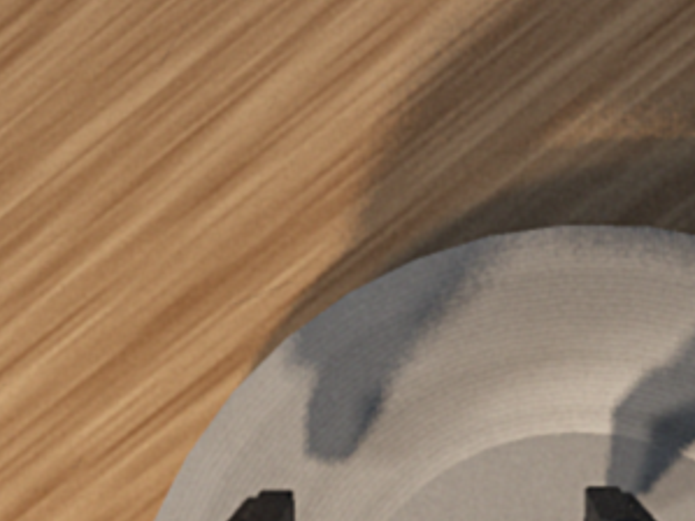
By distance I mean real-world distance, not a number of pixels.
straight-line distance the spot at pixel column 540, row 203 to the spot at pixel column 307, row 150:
62 millimetres
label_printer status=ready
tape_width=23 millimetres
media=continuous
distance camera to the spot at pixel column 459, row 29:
212 millimetres
